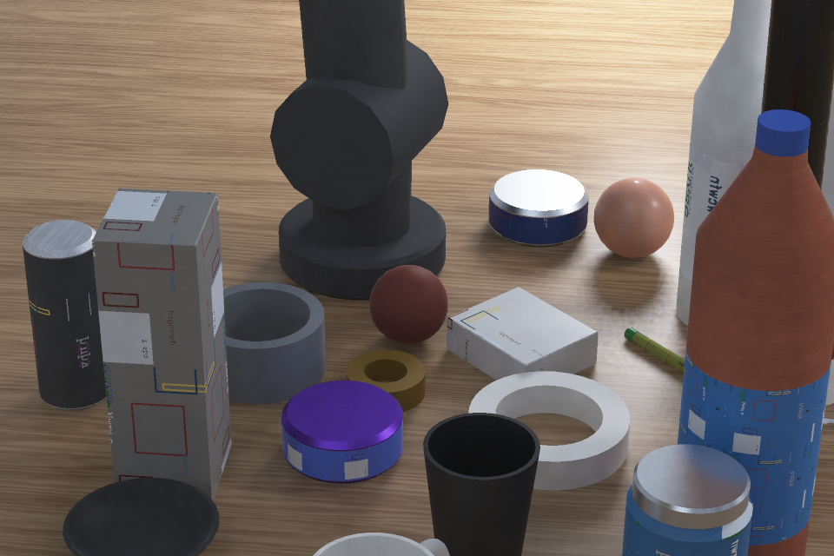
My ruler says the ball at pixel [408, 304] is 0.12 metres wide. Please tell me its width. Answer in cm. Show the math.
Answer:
Actual size ≈ 12.0 cm (your figure)
There's nothing to calculate: the width is 12.0 cm.
